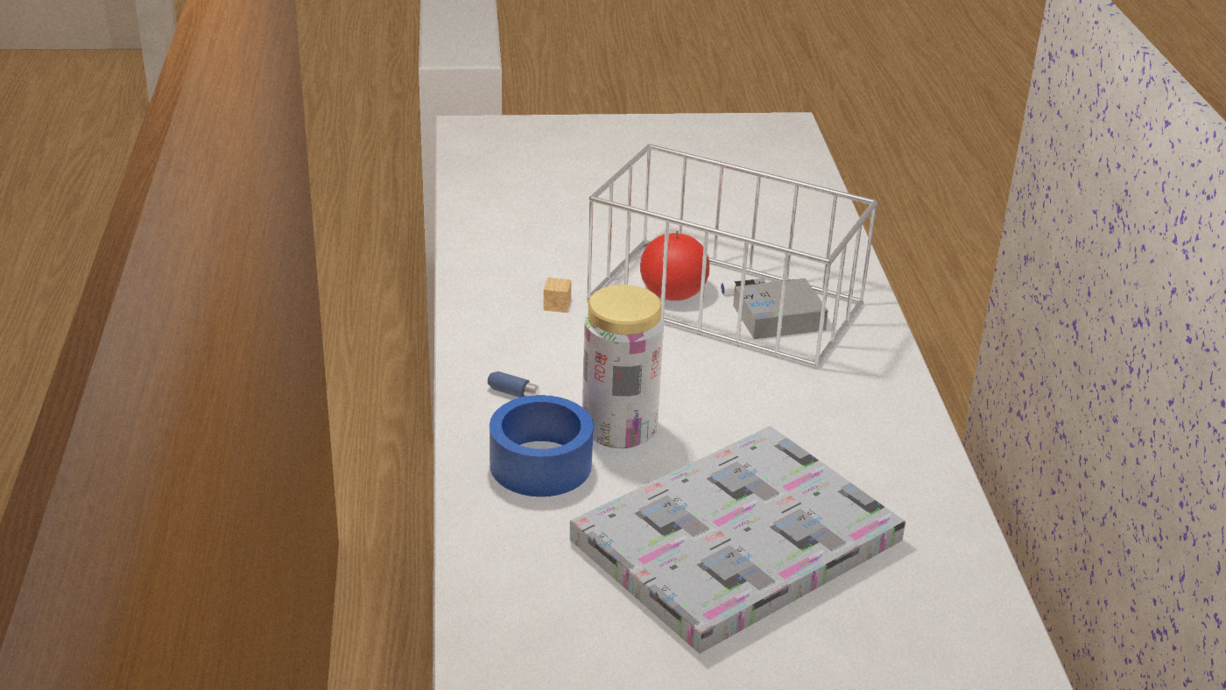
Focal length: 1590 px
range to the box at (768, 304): 1.76 m.
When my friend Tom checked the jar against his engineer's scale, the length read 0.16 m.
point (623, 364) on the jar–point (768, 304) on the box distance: 0.3 m.
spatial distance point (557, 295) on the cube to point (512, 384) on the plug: 0.17 m.
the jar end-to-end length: 0.16 m.
